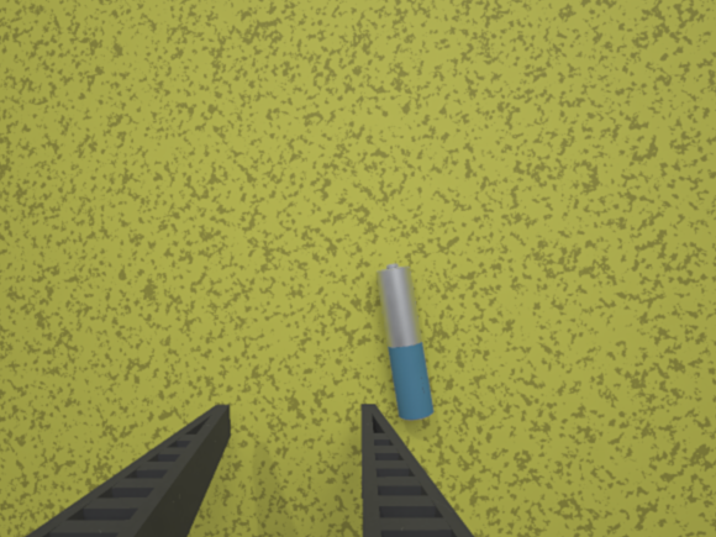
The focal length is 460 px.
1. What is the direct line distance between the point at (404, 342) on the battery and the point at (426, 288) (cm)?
approximately 2 centimetres
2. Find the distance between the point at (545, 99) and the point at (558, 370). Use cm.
approximately 8.3 centimetres
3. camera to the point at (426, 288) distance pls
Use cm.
approximately 14.3 centimetres
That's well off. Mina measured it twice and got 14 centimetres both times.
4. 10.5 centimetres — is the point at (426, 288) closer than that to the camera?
no
